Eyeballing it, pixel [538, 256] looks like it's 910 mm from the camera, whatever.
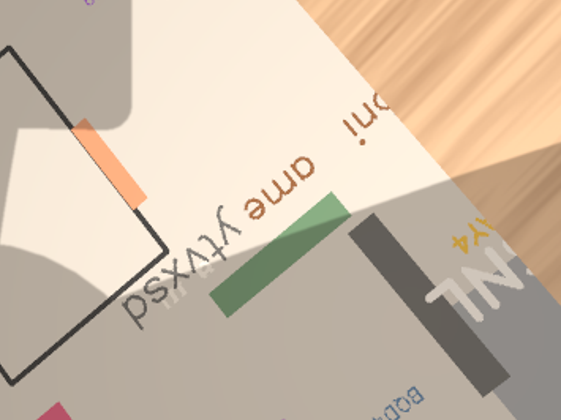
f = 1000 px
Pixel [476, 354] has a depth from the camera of 219 mm.
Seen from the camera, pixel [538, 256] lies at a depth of 218 mm.
